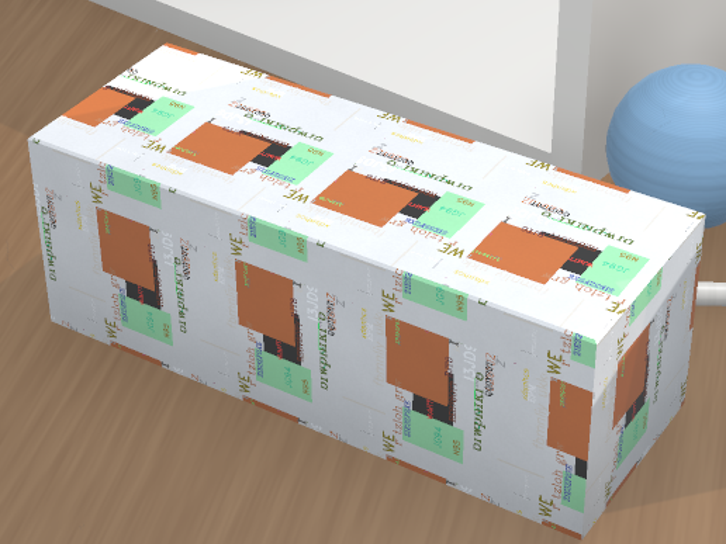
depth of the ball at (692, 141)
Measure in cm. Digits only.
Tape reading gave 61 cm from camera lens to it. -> 61
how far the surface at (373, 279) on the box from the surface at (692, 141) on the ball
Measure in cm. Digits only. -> 14.7
